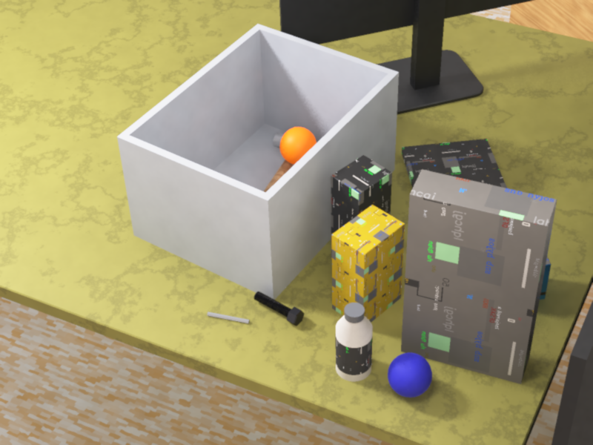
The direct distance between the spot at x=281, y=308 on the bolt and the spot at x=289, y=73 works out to 0.5 m.
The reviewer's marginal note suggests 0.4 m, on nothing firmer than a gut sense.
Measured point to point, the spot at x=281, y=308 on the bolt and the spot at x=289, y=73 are 0.5 m apart.
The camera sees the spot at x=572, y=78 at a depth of 2.3 m.
